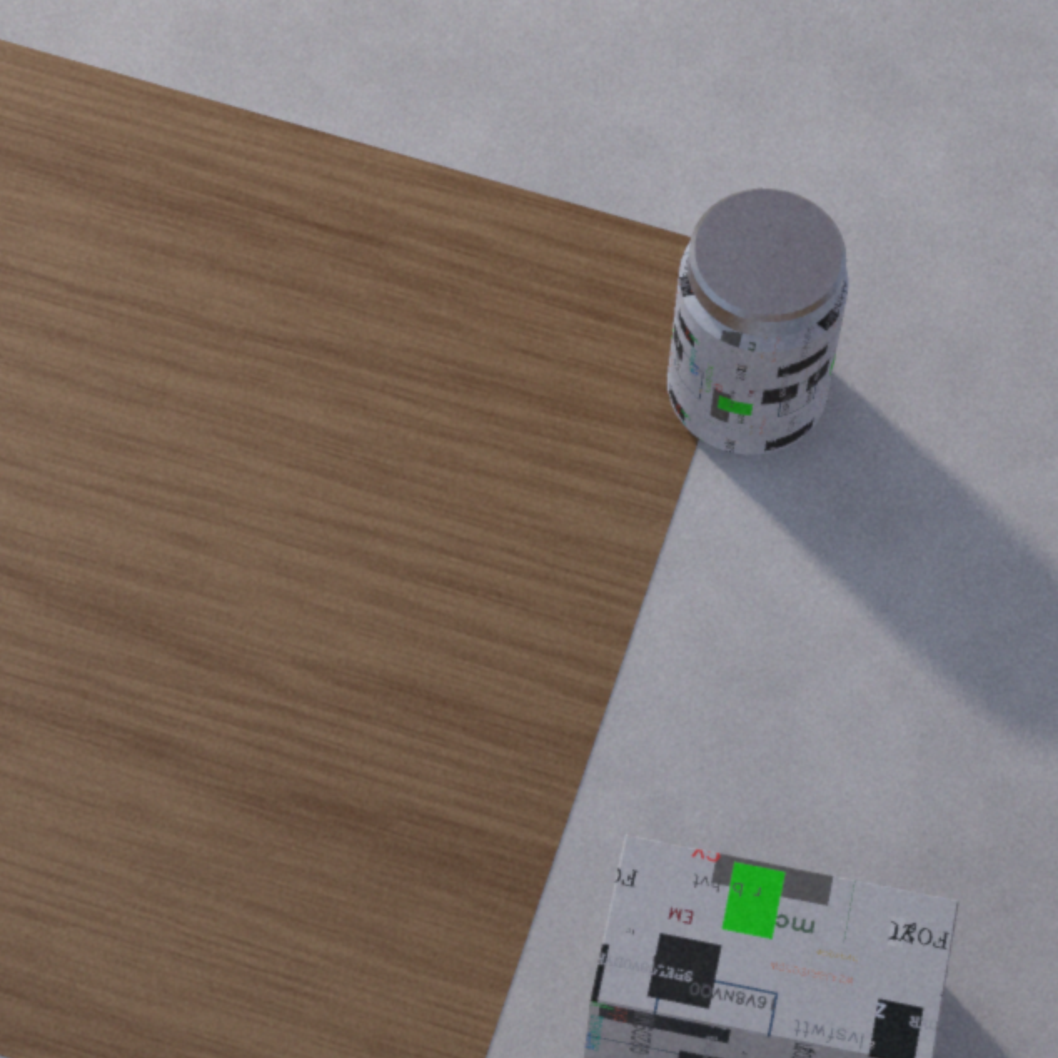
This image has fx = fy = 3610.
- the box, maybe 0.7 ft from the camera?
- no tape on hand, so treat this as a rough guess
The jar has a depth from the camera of 4.5 ft.
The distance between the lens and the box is 4.2 ft.
